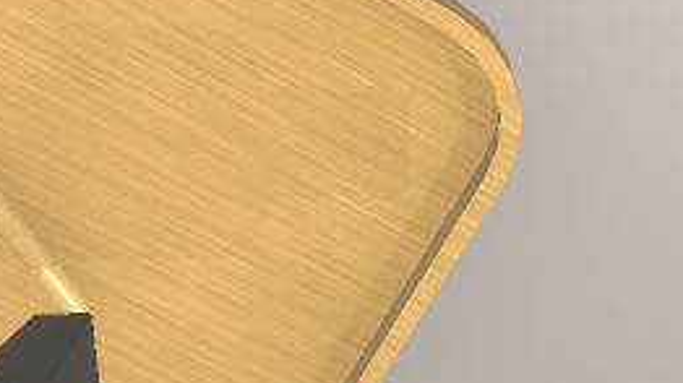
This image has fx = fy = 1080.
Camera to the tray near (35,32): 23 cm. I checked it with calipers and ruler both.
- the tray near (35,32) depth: 23 cm
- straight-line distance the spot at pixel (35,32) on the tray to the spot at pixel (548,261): 12.1 cm
